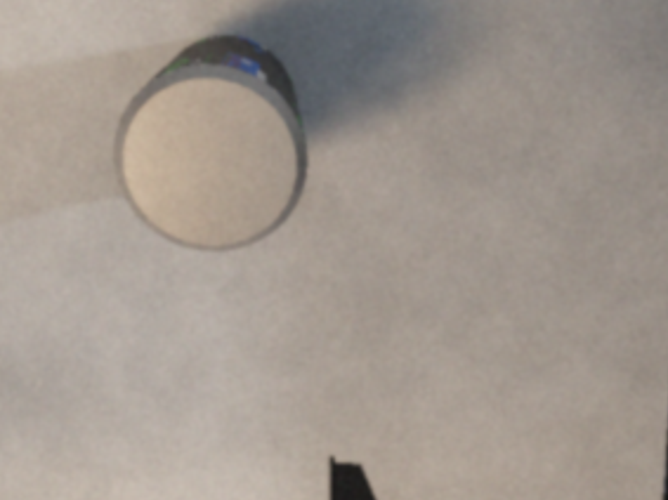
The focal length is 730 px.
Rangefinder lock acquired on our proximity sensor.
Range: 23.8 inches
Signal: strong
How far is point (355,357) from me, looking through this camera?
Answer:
Approx. 16.5 inches.
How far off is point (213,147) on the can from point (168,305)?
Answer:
Approx. 6.8 inches.
